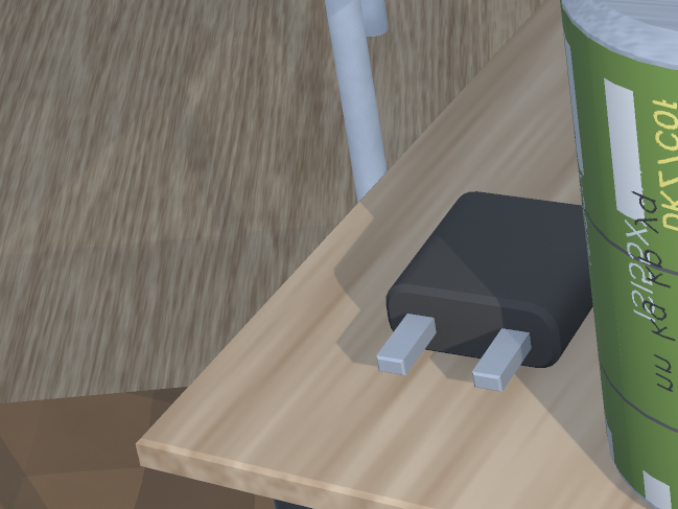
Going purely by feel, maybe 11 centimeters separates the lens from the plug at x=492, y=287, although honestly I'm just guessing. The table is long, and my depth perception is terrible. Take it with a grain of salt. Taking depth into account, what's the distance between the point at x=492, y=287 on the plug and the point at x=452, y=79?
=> roughly 184.1 centimeters
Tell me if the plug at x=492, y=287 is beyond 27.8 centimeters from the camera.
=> yep
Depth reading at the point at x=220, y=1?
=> roughly 257.3 centimeters
